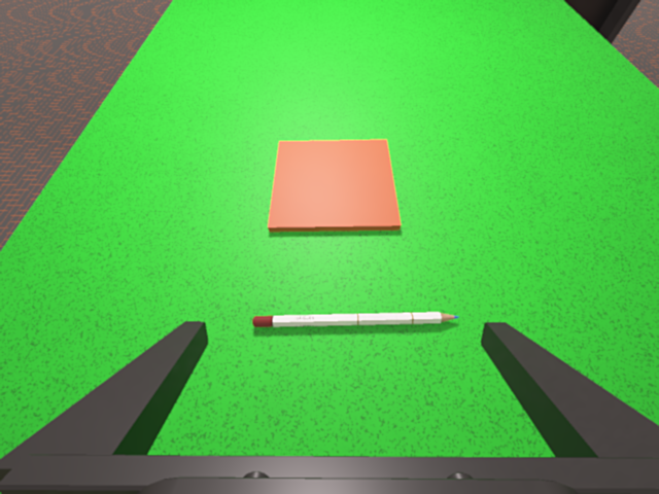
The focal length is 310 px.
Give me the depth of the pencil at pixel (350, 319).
197 mm
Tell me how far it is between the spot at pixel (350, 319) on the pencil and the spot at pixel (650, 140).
346 mm
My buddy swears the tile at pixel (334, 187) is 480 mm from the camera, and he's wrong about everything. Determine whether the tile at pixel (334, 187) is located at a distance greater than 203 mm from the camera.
yep
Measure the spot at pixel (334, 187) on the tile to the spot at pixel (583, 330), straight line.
200 mm
